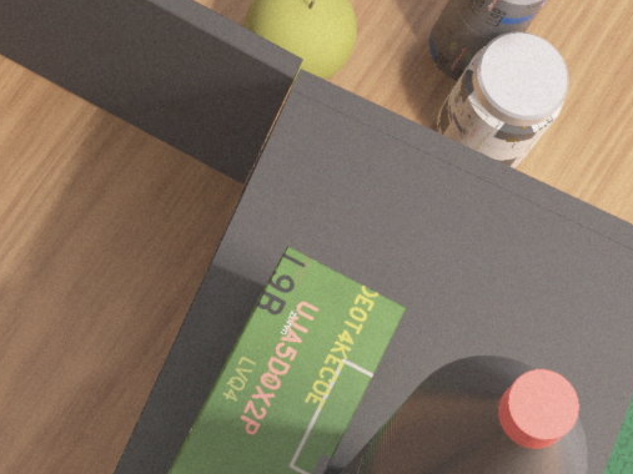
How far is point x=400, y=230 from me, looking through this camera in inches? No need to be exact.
51 in
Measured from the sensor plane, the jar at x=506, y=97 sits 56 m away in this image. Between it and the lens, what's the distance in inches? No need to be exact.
56 m can't be right. It looks like about 56 in.
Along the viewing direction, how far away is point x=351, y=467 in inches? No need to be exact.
44 in
